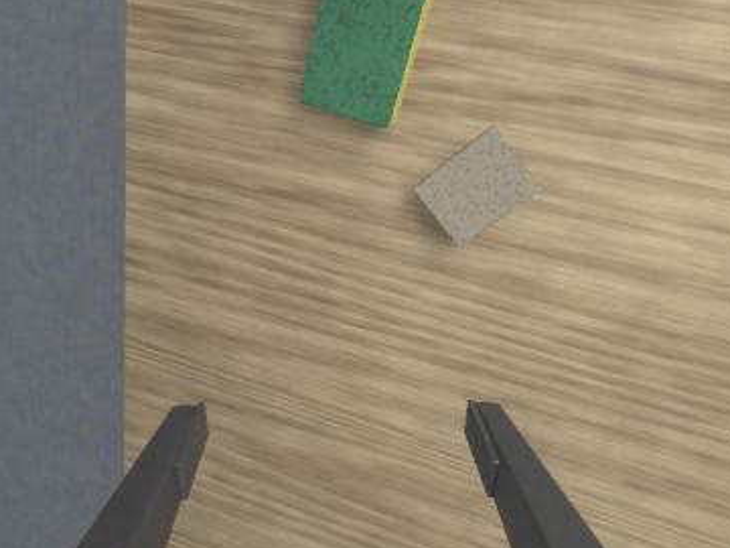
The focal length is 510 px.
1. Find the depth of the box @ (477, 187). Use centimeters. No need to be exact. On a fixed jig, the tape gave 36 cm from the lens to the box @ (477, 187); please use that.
36 cm.
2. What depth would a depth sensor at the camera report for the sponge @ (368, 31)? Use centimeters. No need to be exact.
34 cm.
